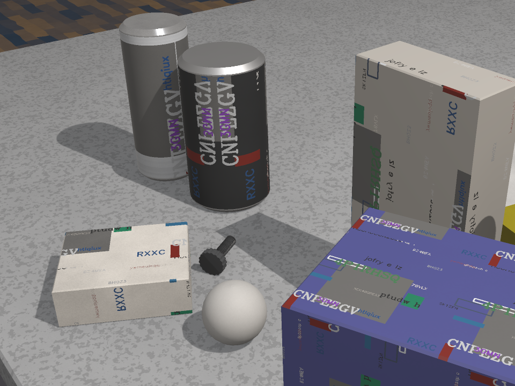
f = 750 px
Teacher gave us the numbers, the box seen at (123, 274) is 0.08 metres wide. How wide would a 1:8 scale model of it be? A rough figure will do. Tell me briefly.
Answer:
Going by the figure you gave, it's 0.01 metres.
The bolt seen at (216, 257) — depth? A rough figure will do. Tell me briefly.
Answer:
The depth is 0.49 metres.
